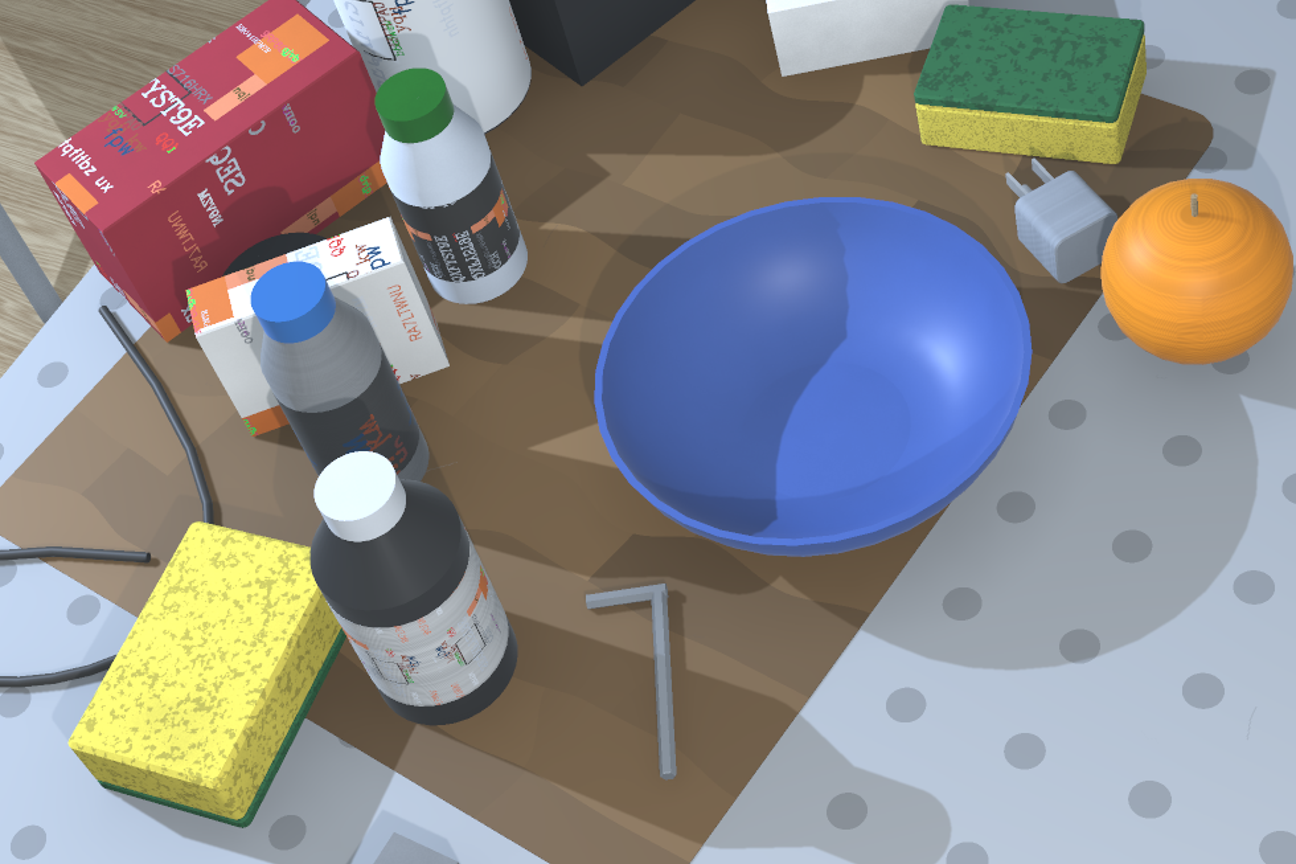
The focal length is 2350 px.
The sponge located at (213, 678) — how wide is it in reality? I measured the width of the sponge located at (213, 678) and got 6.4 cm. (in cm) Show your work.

Physical span ≈ 6.4 cm (from the question)
So the width is 6.4 cm.
